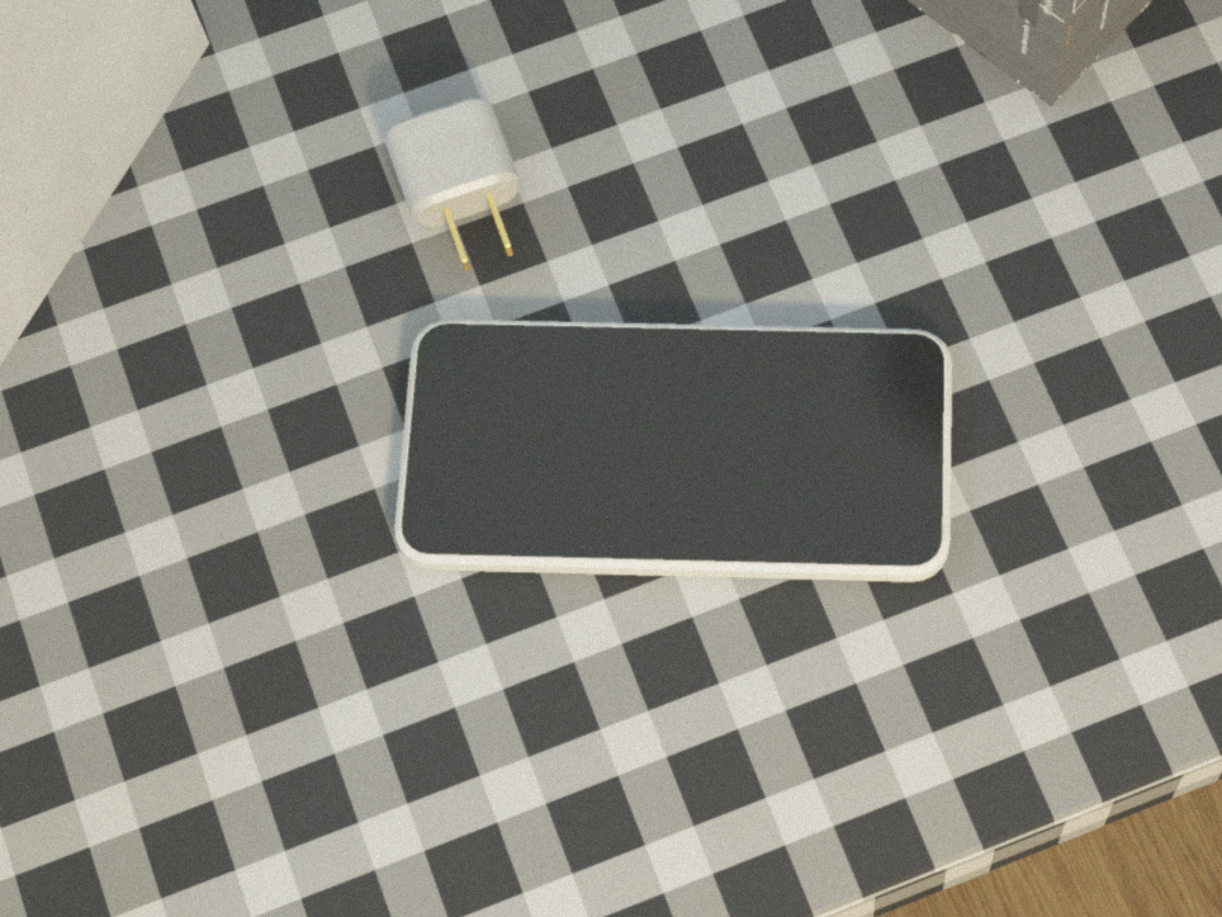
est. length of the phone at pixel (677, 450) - 5.8 inches.
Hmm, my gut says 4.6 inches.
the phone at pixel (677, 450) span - 5.8 inches.
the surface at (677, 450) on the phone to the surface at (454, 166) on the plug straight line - 4.1 inches.
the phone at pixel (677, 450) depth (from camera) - 26.9 inches.
